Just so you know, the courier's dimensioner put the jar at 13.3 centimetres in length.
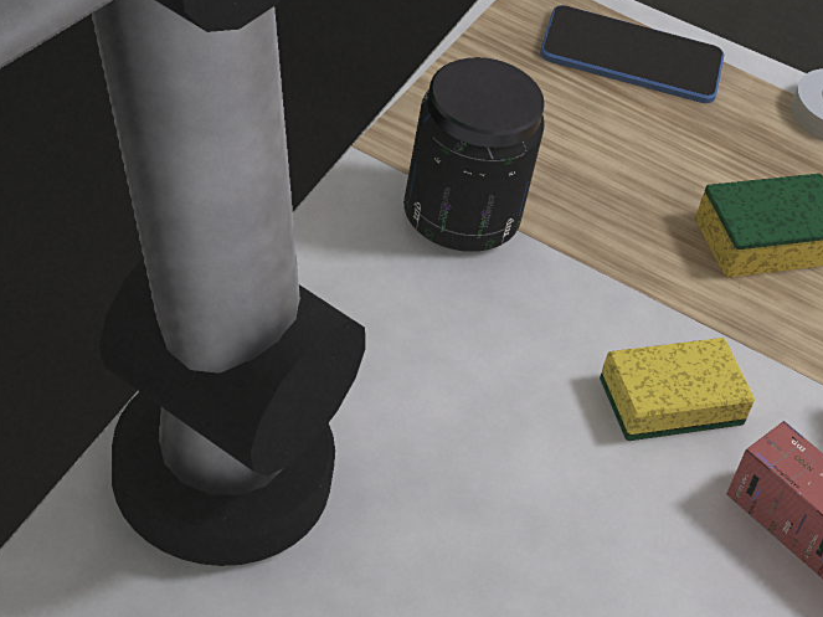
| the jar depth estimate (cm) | 118.3 |
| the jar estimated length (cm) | 13.3 |
